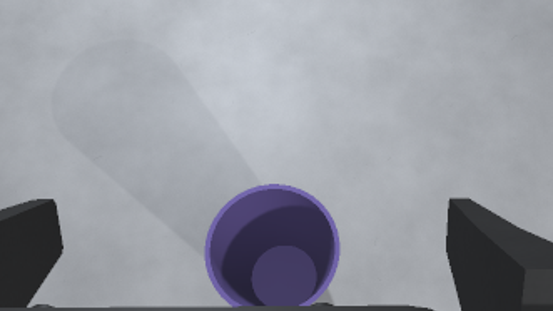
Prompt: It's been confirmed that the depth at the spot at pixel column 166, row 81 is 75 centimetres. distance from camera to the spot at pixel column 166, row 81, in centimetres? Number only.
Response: 75

